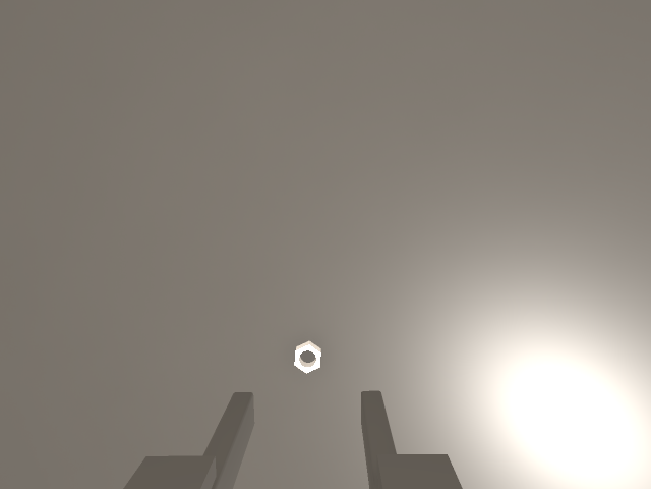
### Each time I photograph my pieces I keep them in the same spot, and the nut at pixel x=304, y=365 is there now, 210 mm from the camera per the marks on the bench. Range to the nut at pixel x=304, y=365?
210 mm

